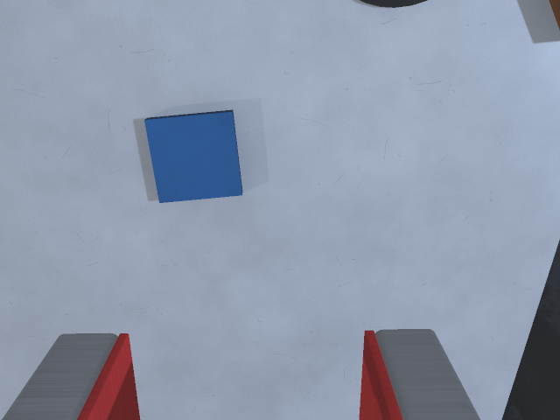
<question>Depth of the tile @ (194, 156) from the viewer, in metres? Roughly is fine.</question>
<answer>It's about 0.3 meters away.</answer>
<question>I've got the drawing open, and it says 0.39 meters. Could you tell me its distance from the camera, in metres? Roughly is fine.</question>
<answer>No need to estimate: it's 0.39 meters.</answer>
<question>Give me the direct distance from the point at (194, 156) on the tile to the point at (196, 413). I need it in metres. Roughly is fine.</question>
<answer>It comes to 0.26 meters.</answer>
